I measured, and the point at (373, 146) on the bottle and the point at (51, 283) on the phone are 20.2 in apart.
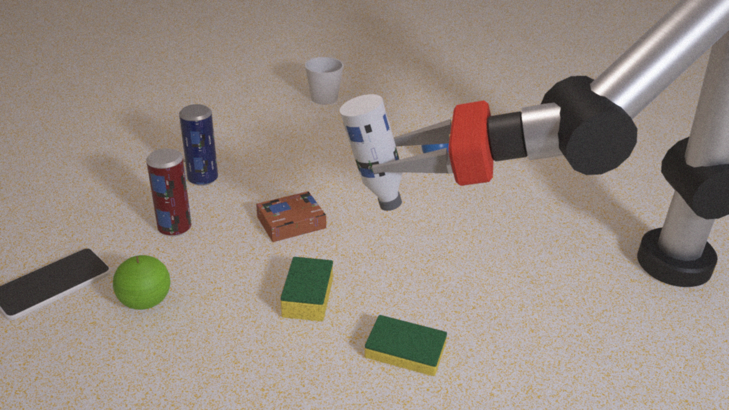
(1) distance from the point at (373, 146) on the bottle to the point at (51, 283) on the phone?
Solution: 20.2 in
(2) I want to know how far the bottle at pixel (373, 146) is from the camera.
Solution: ~35.5 in
